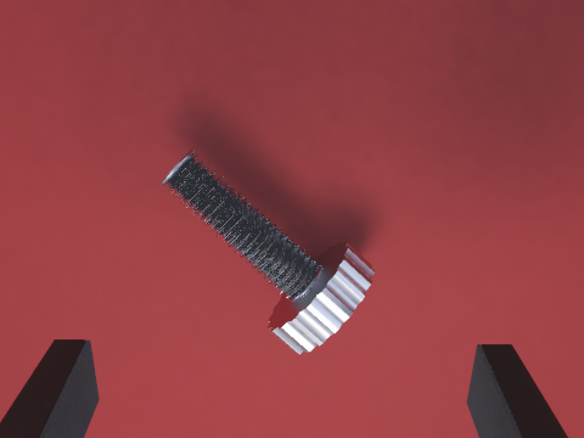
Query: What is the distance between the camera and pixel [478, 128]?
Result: 20.2 cm
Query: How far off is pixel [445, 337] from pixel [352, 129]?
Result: 8.4 cm
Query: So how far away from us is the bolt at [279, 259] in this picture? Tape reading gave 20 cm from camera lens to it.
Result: 20 cm
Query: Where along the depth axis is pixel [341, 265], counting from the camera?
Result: 19.5 cm
